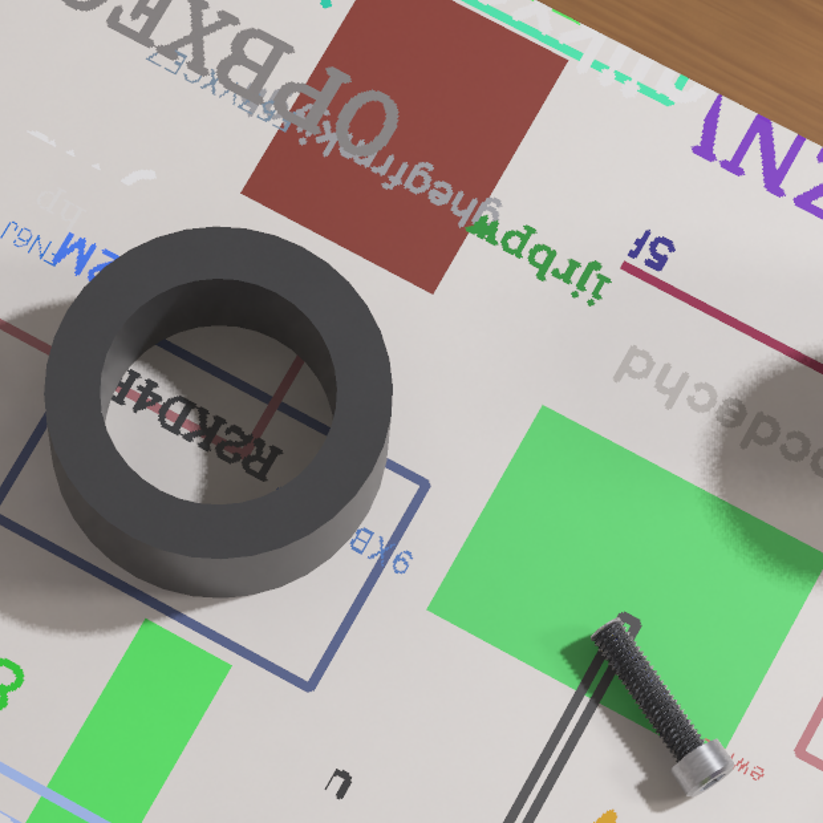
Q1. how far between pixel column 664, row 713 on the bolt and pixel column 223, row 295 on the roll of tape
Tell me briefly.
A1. That's roughly 0.2 m.

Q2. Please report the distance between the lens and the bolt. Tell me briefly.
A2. 1.44 m or so.

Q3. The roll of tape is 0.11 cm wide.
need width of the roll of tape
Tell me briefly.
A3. 0.11 cm can't be right. It looks like about 0.11 m.

